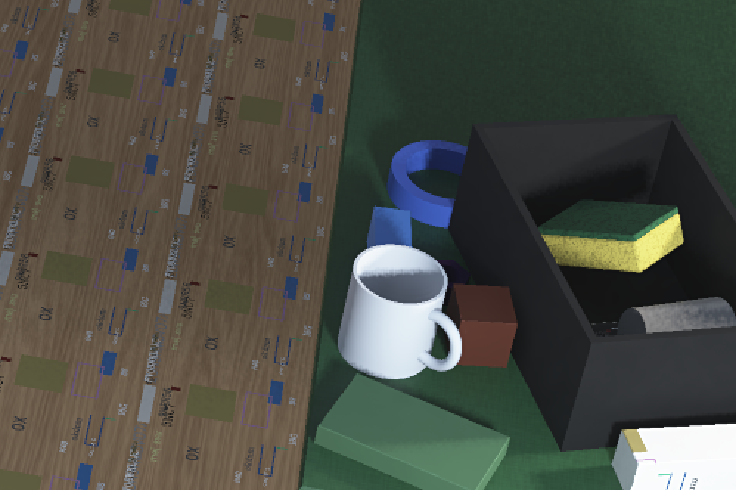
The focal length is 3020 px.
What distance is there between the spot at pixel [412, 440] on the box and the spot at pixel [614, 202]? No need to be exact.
0.3 meters.
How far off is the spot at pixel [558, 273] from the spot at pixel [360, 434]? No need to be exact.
0.2 meters.
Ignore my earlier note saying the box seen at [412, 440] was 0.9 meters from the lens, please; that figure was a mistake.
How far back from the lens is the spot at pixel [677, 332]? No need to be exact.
2.5 meters.
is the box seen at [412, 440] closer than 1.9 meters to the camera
No.
